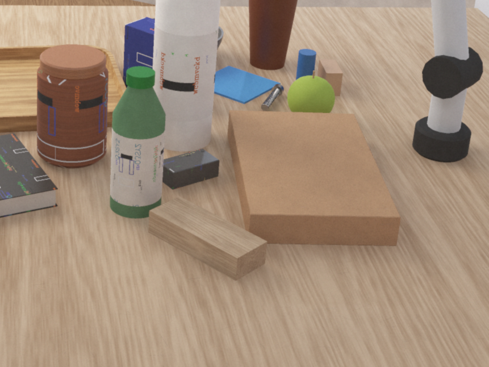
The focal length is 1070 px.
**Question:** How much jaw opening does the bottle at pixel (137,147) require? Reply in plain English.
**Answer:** I'd say 5.4 cm.

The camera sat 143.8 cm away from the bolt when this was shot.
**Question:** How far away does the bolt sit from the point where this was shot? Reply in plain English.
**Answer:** The answer is 143.8 cm.

